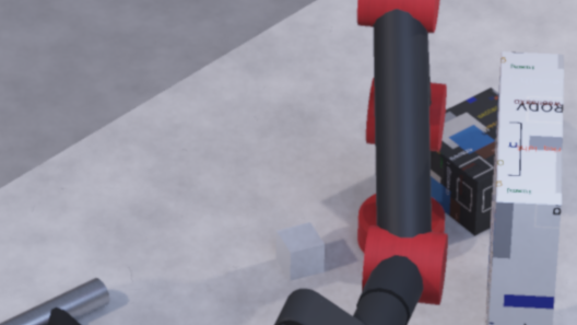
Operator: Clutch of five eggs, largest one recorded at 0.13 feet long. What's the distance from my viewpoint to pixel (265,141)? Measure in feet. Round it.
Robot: 15
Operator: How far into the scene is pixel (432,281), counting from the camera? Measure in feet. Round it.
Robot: 13
